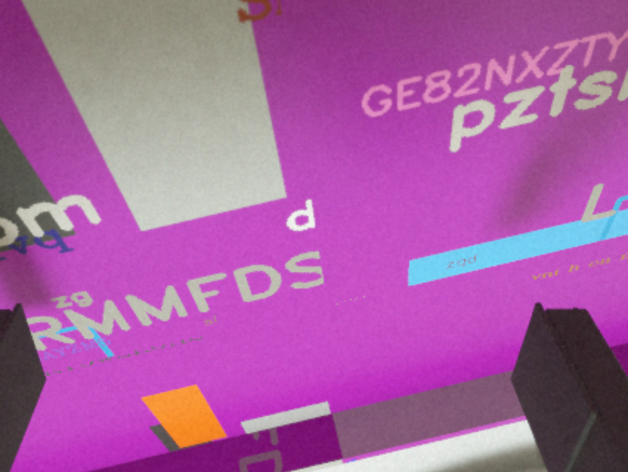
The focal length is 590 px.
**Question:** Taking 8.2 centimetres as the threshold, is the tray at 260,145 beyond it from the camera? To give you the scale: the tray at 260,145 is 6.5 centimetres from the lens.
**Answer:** no

